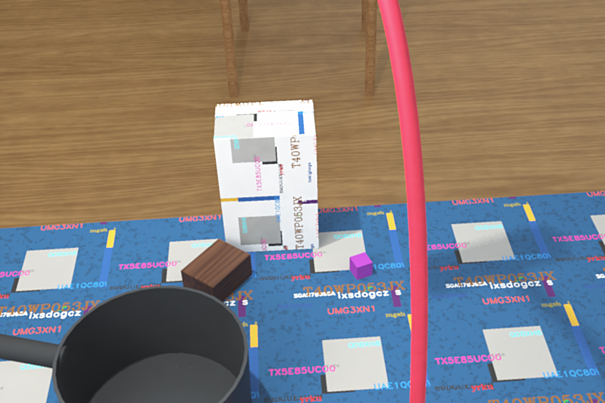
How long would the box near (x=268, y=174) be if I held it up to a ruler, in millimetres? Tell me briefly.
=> Maybe 172 mm.
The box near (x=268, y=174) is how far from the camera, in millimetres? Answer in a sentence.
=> I'd say 912 mm.
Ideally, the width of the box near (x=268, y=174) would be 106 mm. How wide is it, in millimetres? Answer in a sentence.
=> My estimate is 105 mm.
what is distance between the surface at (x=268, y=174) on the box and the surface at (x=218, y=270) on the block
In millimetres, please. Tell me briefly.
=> Somewhere around 116 mm.
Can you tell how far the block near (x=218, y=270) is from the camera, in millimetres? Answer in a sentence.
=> The camera is 914 mm from the block near (x=218, y=270).
